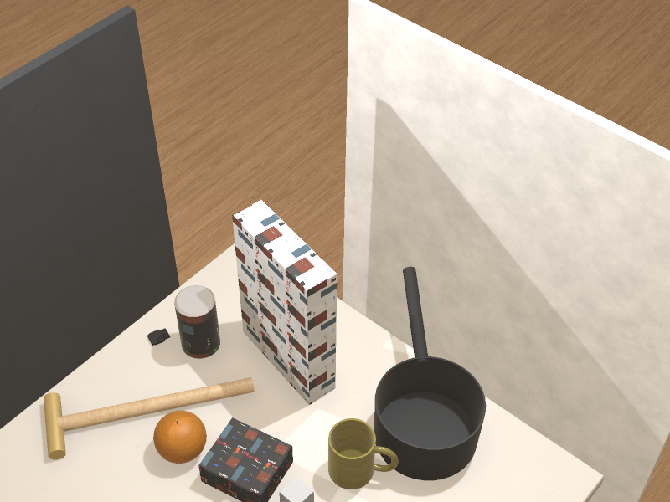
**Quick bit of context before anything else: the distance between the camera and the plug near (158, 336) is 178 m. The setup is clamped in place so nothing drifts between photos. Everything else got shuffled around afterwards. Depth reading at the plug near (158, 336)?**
I think there's been a mix-up: it looks like 178 cm, not 178 m.

